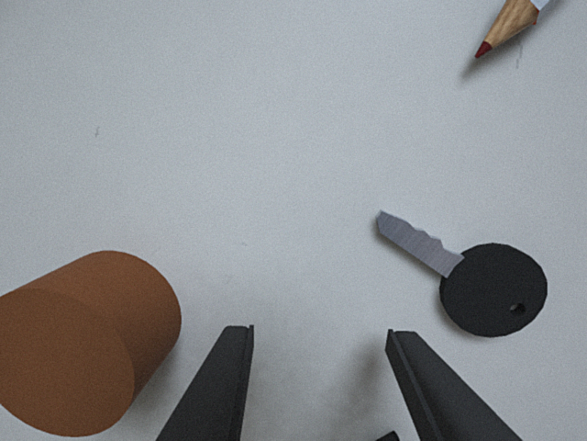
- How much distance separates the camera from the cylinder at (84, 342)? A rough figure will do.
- 8 cm
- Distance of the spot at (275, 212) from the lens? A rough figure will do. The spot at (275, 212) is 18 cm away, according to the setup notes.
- 18 cm
